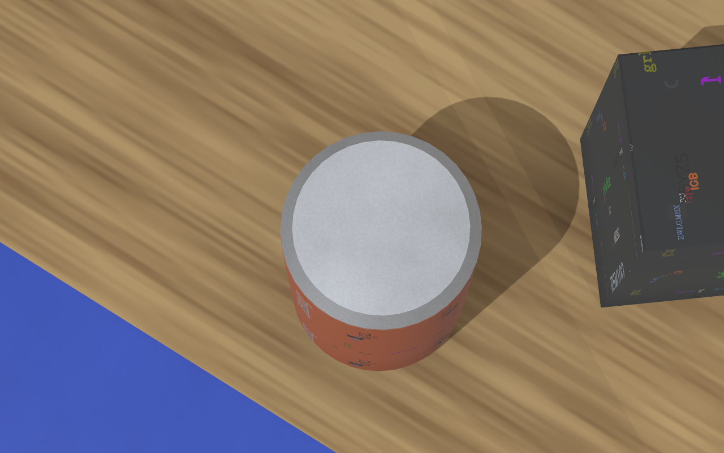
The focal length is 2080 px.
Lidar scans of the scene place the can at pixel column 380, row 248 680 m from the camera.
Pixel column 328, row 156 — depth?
681 millimetres.
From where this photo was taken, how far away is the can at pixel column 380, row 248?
It looks closer to 675 millimetres, so I'd double-check that 680 m.
